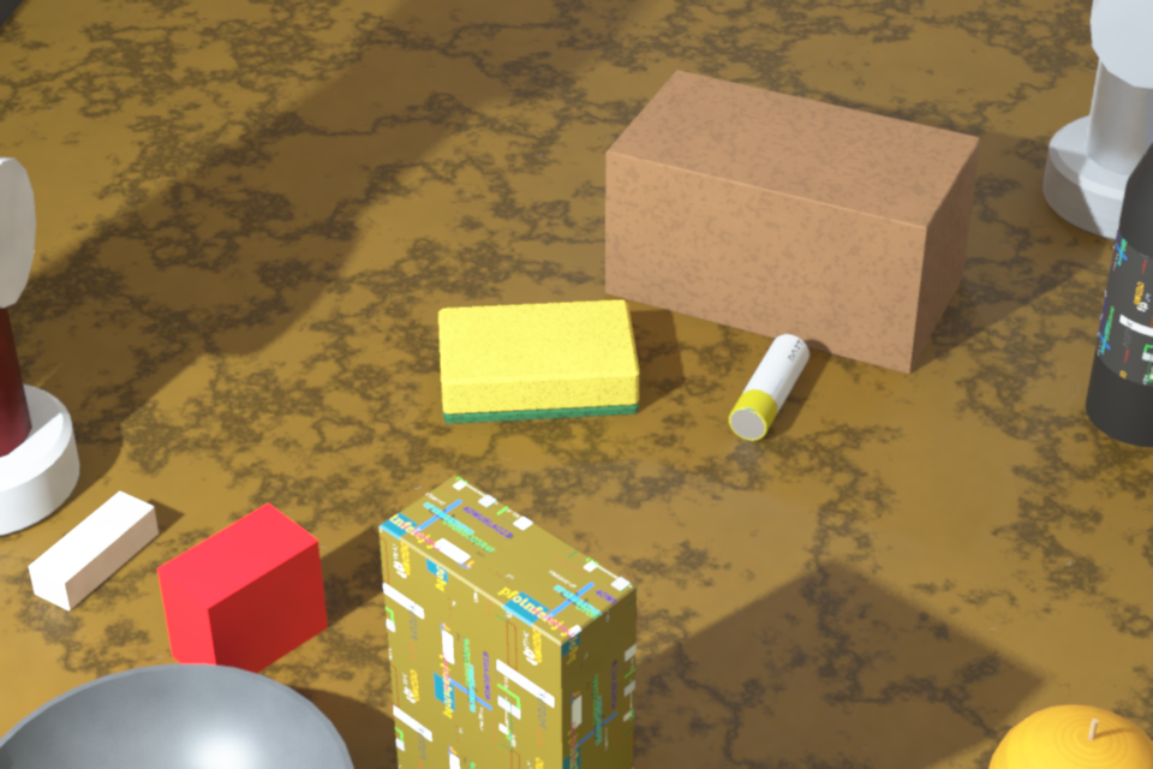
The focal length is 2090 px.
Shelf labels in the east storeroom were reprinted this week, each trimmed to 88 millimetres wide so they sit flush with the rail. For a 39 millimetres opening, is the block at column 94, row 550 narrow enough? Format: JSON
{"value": true}
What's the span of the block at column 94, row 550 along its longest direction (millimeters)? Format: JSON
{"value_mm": 68}
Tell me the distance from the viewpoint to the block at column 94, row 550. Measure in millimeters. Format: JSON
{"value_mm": 1004}
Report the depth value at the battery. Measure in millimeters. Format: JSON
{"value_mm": 1101}
